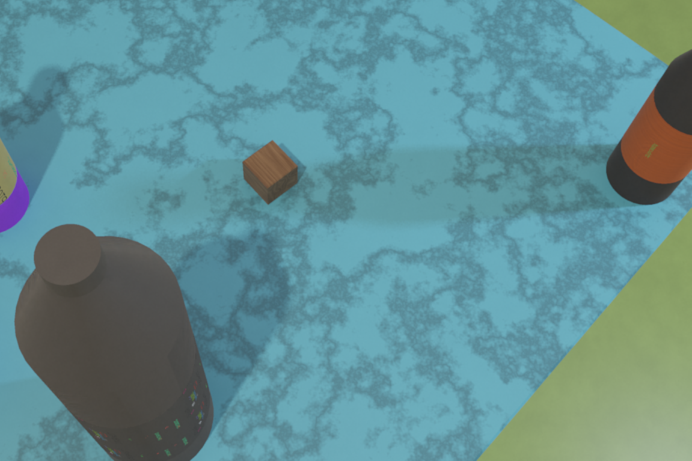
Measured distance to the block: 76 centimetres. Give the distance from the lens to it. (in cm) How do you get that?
Depth = 76.0 cm (your figure)
Answer: 76.0 cm
